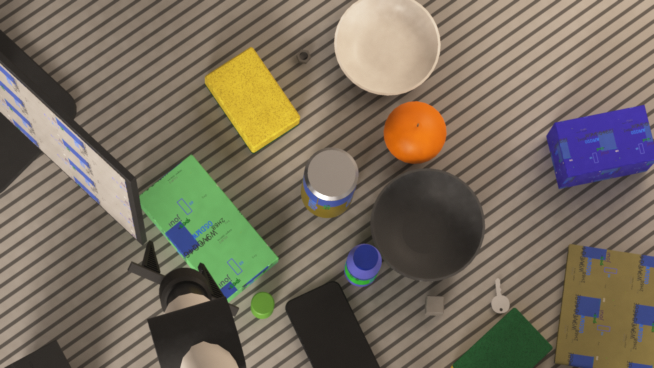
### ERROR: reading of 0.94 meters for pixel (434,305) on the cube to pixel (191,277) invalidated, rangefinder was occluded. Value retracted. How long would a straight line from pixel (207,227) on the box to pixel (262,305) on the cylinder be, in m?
0.12 meters

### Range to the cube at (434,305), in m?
2.8 meters

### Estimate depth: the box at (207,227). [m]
2.79 meters

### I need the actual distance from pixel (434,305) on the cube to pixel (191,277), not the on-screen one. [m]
0.44 meters

